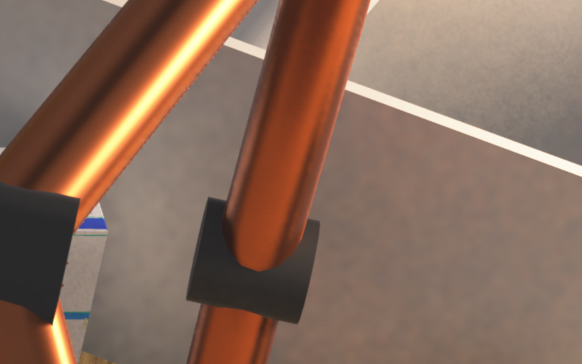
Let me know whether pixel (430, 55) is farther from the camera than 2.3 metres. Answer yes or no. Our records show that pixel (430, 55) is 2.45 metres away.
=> Yes
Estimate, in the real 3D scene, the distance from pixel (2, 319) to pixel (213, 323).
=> About 0.56 metres
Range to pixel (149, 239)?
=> About 2.19 metres
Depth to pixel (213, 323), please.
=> About 2.08 metres
